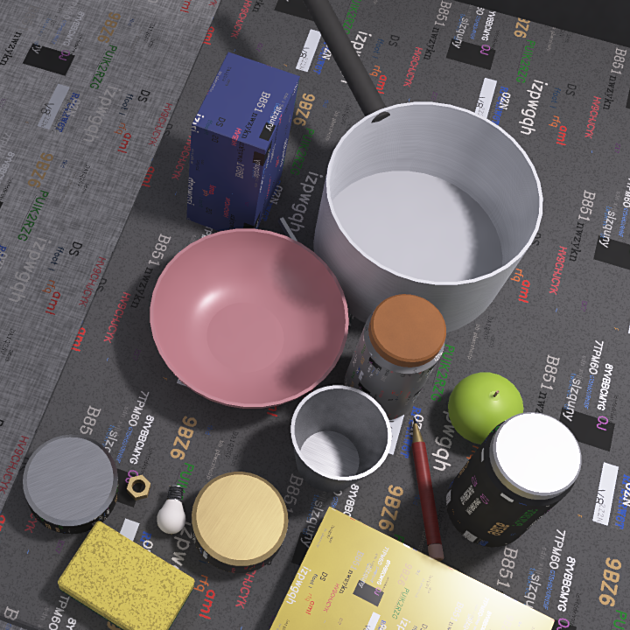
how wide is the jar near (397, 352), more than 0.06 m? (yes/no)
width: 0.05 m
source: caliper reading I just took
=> no
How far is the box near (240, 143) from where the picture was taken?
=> roughly 0.76 m
